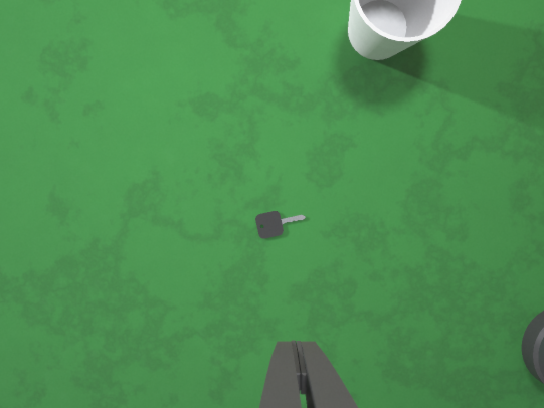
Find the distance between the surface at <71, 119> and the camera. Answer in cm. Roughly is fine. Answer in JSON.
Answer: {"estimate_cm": 37}
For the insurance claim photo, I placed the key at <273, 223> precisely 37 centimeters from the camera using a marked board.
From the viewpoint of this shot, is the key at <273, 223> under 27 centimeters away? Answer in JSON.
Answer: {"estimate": false}
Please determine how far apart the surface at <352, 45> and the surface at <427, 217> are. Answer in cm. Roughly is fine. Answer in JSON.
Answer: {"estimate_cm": 19}
